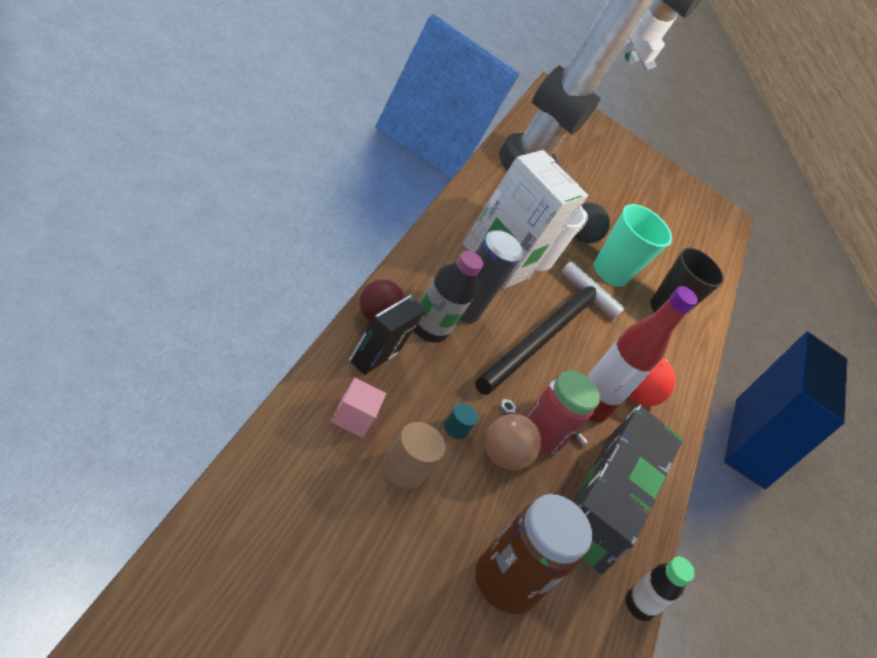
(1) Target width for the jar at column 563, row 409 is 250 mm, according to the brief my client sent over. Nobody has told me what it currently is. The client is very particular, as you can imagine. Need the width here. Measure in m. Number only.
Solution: 0.061
